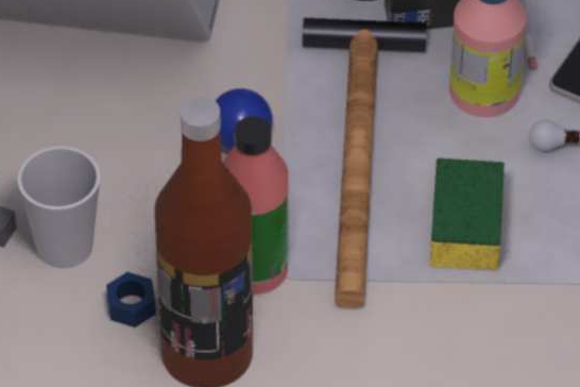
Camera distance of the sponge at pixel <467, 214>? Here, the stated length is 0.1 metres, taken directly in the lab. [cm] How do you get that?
Actual span ≈ 10.0 cm (given)
Endpoints: (464, 267), (471, 160)
Span in pixels = √((471 − 464)² + (267 − 160)²) = 107 px
Focal length ≈ 3090 px
Depth = focal length × actual span / span in pixels = 3090 × 10.0 / 107 = 288.8 cm
